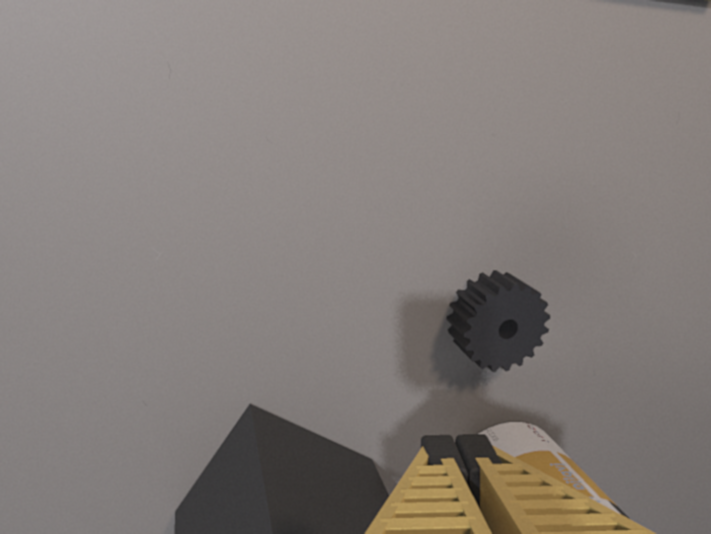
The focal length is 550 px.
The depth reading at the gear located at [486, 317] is 26.5 cm.
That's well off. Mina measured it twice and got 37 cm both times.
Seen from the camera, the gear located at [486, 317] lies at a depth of 37 cm.
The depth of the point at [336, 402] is 39.3 cm.
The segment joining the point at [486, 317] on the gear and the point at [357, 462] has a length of 13.8 cm.
